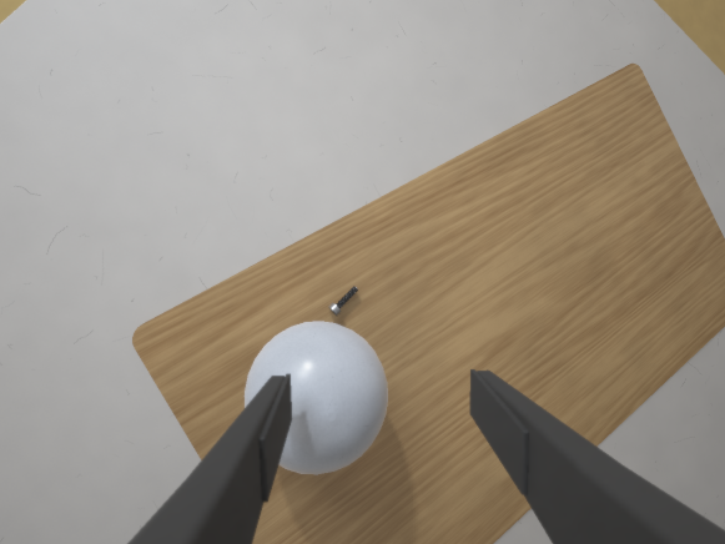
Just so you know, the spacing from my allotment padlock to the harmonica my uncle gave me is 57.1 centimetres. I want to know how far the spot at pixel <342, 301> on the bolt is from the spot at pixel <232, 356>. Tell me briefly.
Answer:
Around 6.6 centimetres.
